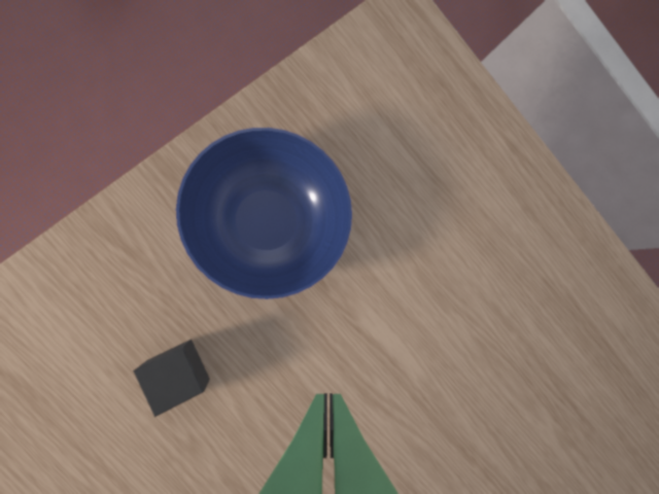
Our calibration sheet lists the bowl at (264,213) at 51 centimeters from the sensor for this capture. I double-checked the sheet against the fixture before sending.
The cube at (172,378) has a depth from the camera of 42 centimeters.
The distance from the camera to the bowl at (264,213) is 51 centimeters.
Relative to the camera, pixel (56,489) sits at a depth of 44 centimeters.
